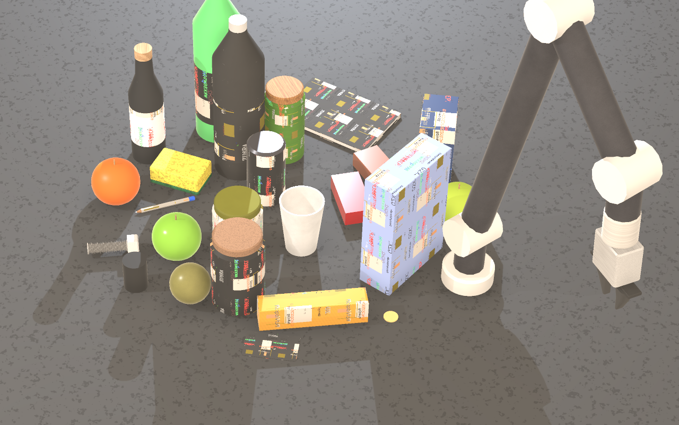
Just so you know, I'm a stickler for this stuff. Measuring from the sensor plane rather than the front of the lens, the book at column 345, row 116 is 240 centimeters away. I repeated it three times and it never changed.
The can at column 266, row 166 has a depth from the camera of 221 centimeters.
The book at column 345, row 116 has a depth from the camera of 240 centimeters.
